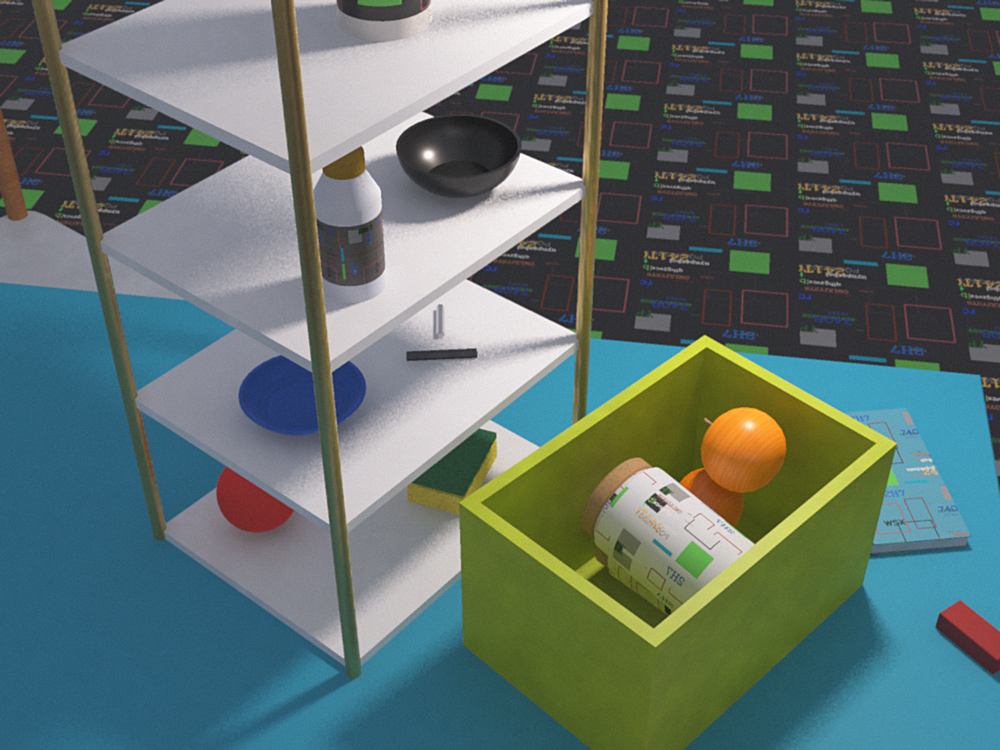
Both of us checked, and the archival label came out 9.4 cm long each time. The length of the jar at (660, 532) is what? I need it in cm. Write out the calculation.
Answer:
Distance from the camera: about 110.4 cm
Edges: (602, 481), (713, 578)
Size in pixels = sqrt((713 - 602)^2 + (578 - 481)^2) = 147 px
Focal length: about 1410 px
Actual size = distance from the camera * size in pixels / focal length = 110.4 * 147 / 1410 = 11.5 cm
